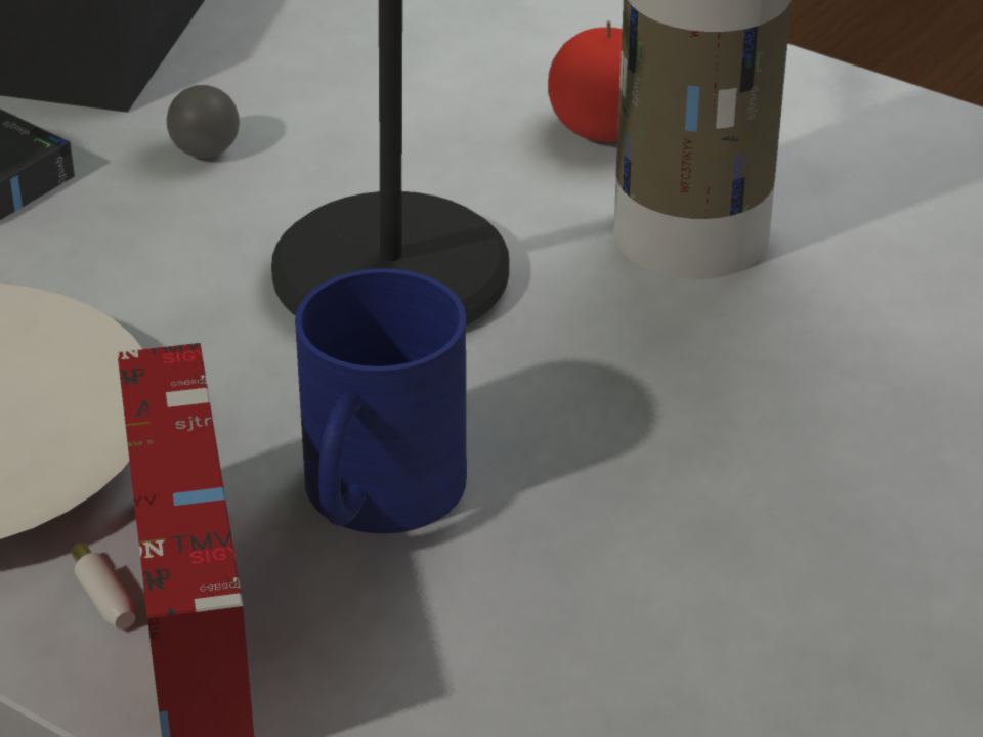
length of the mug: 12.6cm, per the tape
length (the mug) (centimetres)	12.6
